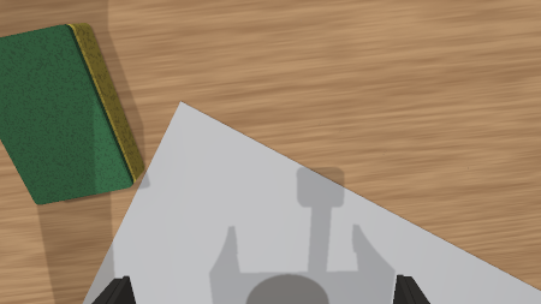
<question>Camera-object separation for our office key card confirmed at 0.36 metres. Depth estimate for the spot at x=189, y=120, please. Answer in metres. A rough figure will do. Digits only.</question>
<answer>0.27</answer>
